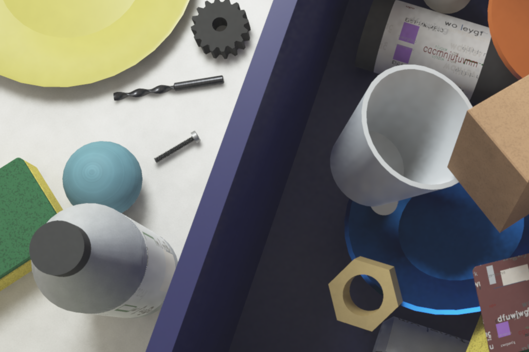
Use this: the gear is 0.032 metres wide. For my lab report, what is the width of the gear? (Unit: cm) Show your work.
Actual size ~ 3.2 cm, as given
There's nothing to calculate: the width is 3.2 cm.
